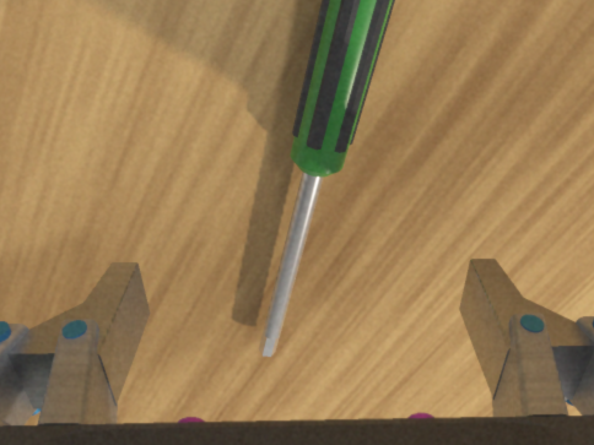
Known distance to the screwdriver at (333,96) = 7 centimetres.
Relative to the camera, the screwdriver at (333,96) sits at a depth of 7 centimetres.
